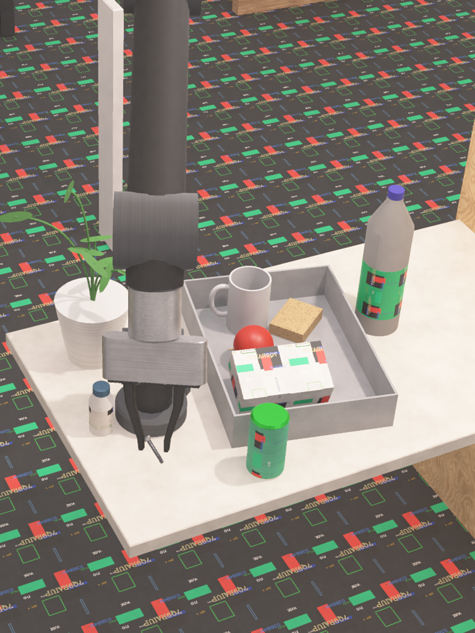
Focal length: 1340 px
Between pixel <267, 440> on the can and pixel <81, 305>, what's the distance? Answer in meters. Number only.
0.45
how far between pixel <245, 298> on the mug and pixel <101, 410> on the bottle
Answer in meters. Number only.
0.39
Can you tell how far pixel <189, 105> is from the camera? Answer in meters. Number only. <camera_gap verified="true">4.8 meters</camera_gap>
4.8
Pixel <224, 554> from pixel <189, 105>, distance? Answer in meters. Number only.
2.13
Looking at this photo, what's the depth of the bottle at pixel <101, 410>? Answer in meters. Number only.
2.29
